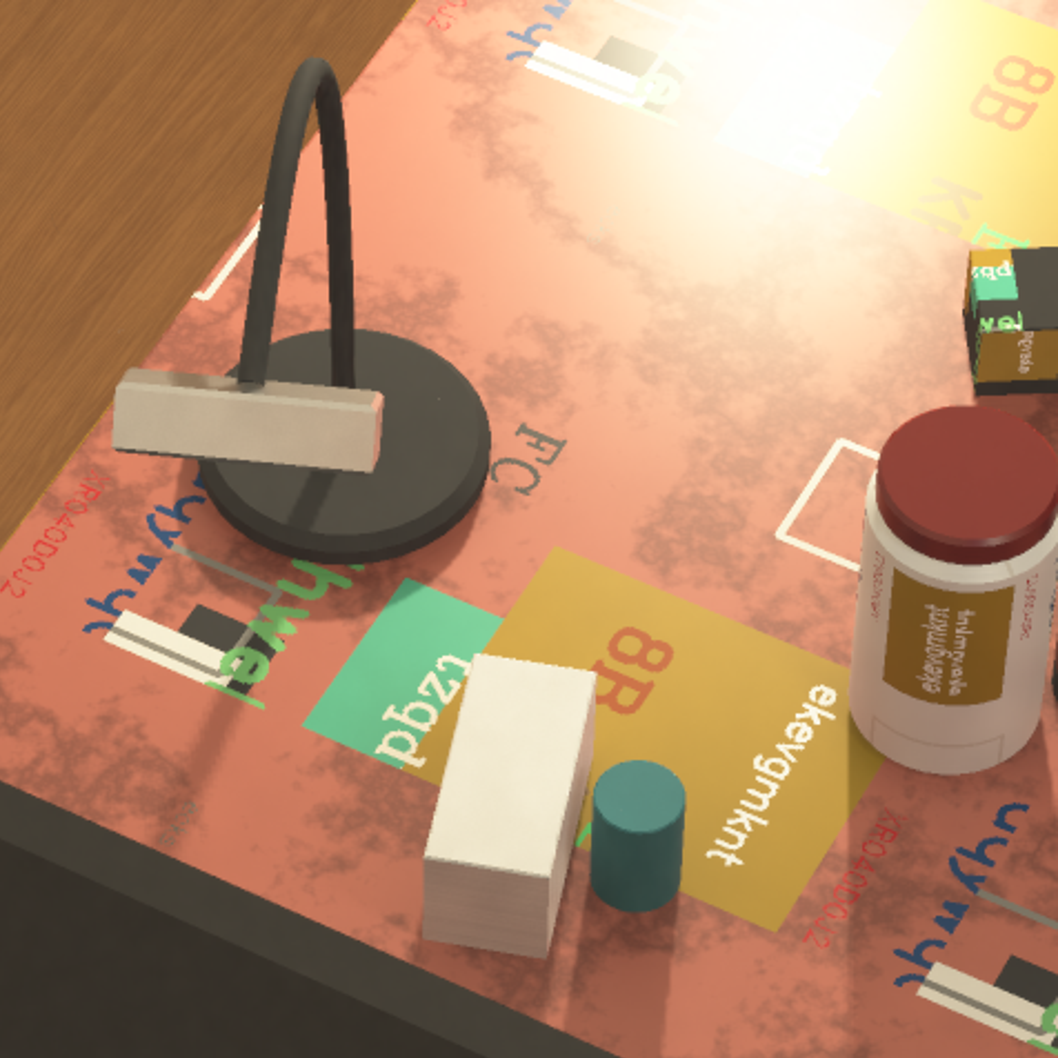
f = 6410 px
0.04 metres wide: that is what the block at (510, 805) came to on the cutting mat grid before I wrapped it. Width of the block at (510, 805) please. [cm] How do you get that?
Actual span: about 4.0 cm (your figure)
So the width is 4.0 cm.
